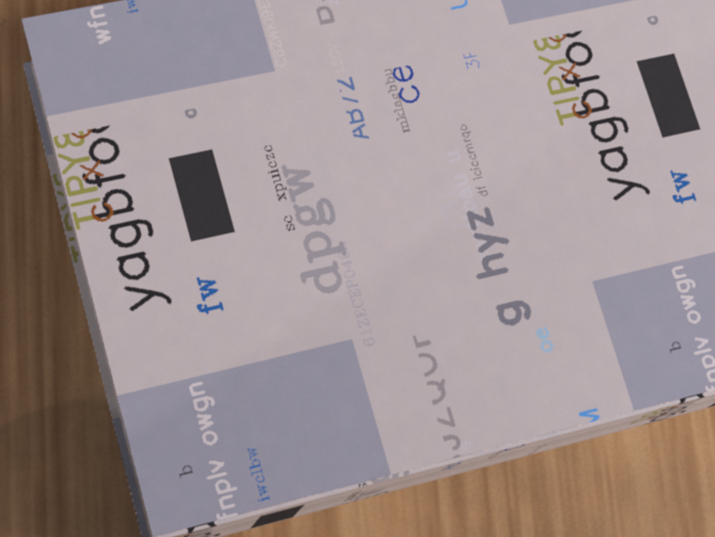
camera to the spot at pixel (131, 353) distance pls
~420 mm
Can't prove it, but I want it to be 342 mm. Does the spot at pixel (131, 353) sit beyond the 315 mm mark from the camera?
Yes
